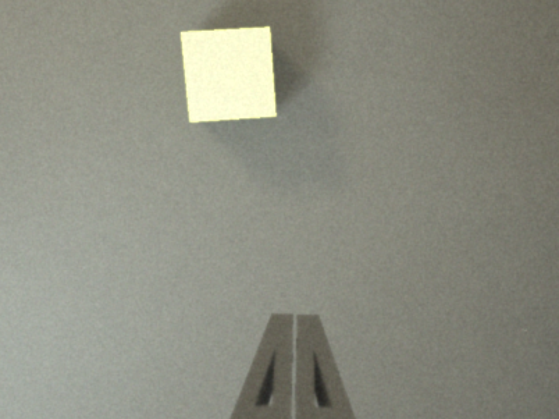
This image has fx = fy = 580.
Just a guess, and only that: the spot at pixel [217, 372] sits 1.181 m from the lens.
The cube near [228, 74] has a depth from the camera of 0.161 m.
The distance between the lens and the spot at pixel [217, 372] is 0.203 m.
